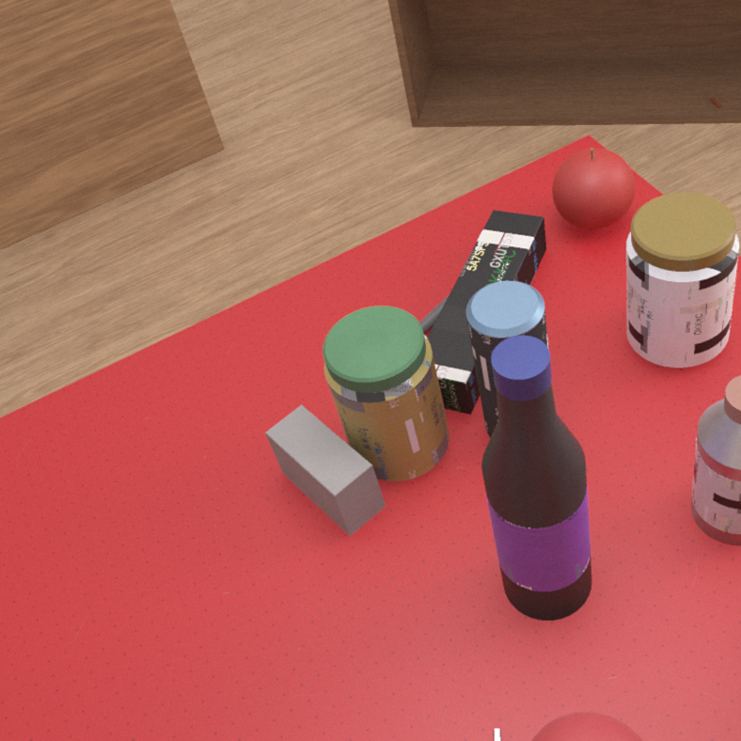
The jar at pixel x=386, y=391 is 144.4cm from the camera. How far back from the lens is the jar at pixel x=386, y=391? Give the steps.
Depth = 144.4 cm (as stated)
No estimate is needed, so the answer is 144.4 cm.
